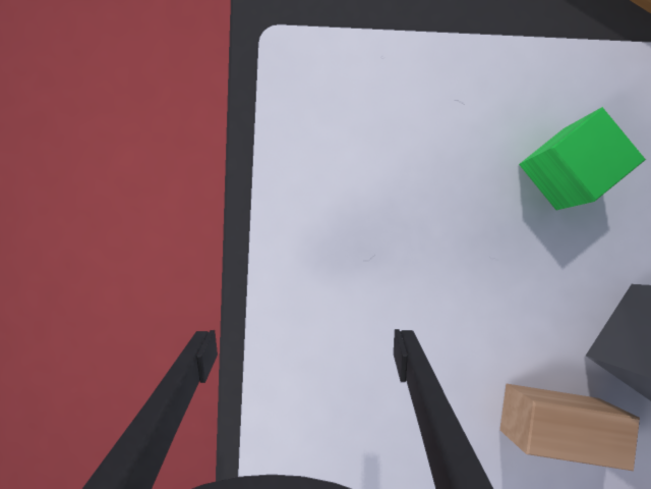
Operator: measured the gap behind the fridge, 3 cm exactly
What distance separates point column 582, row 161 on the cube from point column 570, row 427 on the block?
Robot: 13.2 cm
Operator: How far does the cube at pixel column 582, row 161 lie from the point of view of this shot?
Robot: 20.2 cm
